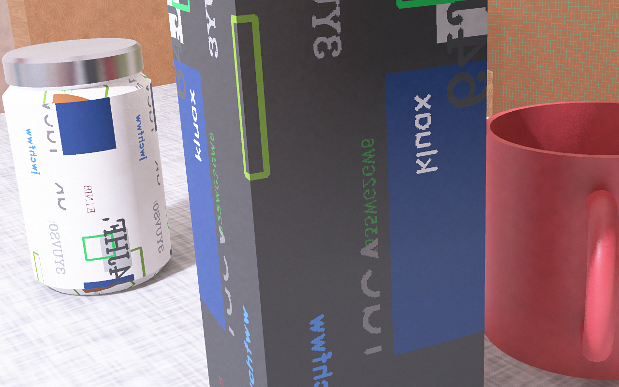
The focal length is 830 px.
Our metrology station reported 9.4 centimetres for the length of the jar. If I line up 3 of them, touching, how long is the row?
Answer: 28.2 centimetres
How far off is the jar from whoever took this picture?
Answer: ~28.5 centimetres
